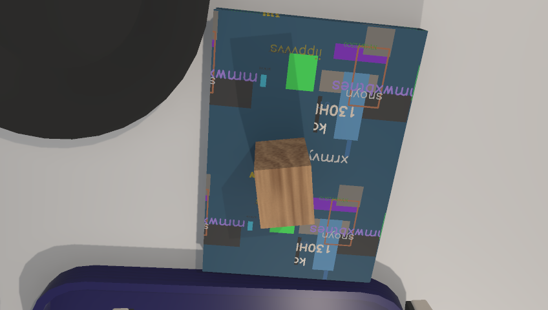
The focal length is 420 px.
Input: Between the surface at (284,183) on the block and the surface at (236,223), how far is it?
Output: approximately 81 millimetres
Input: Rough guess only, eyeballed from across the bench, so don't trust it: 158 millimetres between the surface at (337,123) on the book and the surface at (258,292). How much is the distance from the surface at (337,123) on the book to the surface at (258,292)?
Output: approximately 149 millimetres
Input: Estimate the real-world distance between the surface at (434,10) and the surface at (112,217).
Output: approximately 276 millimetres
